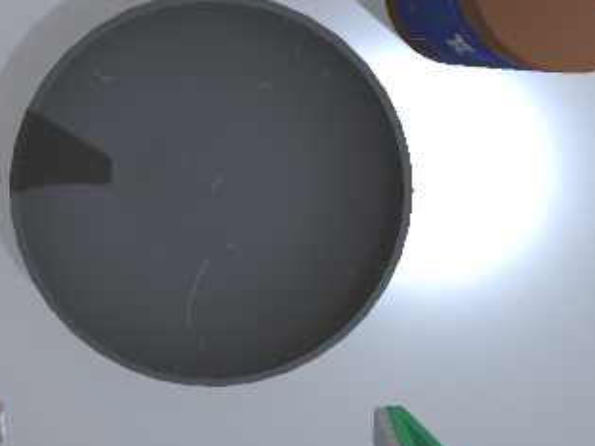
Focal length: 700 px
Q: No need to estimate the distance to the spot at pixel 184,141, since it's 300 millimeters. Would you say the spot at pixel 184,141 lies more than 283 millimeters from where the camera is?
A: Yes.
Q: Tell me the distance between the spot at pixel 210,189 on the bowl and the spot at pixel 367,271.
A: I get 76 millimeters.
